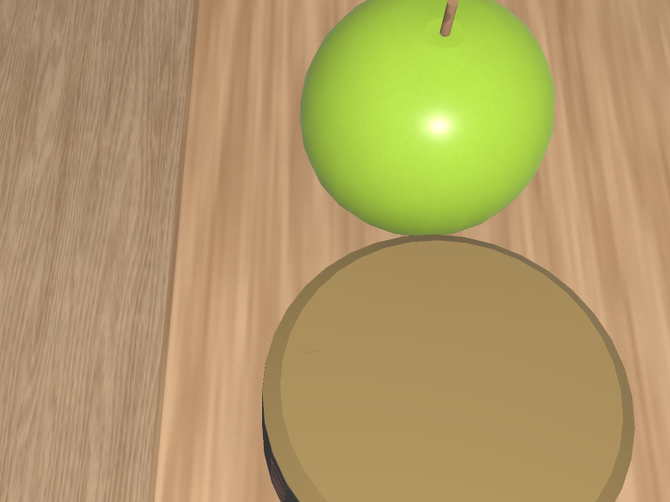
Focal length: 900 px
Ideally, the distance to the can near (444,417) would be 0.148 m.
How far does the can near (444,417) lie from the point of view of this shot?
Approximately 0.204 m.
